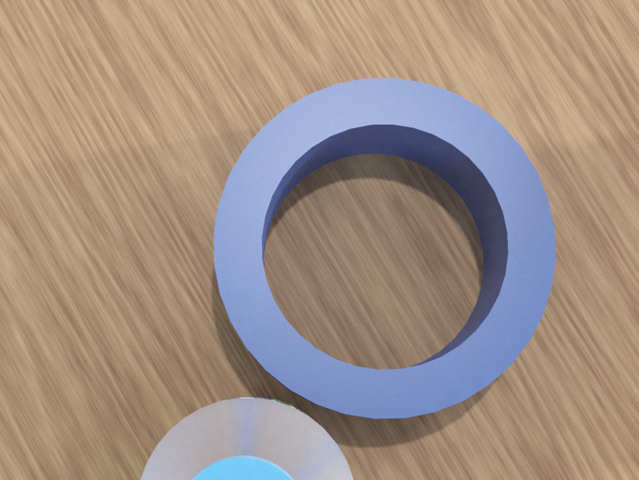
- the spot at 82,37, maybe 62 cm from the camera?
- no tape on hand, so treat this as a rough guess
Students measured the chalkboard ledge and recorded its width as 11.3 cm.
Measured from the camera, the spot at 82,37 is 44 cm away.
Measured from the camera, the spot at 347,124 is 39 cm away.
